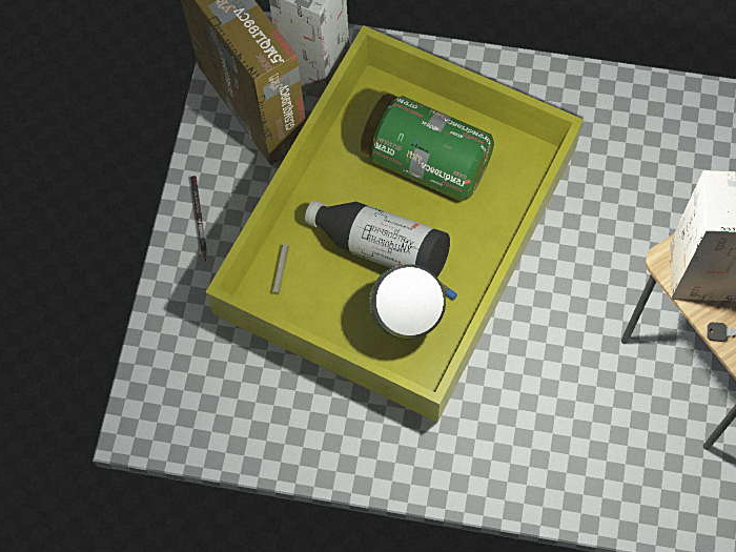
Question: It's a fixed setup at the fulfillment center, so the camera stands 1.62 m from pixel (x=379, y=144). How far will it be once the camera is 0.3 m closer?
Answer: 1.32 m

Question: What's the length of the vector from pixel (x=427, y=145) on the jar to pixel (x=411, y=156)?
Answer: roughly 0.02 m

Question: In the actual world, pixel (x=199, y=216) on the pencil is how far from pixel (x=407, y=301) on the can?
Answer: roughly 0.3 m

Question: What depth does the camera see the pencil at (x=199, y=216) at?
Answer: roughly 1.66 m

